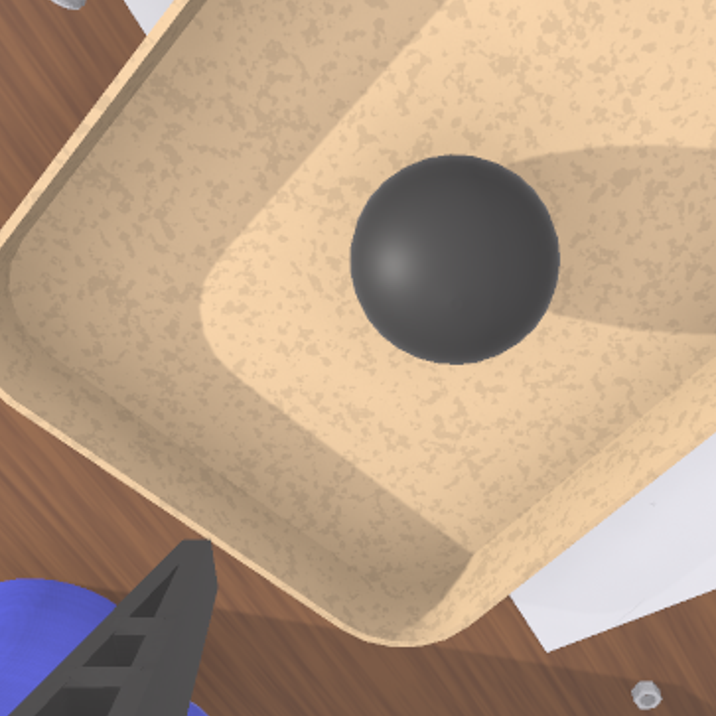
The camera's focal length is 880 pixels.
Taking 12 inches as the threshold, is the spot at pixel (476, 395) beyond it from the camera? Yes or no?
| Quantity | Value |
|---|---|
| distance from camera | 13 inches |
yes
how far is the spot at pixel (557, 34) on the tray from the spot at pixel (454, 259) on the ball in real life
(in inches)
around 3.4 inches
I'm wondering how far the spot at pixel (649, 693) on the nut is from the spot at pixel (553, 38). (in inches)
around 11.4 inches
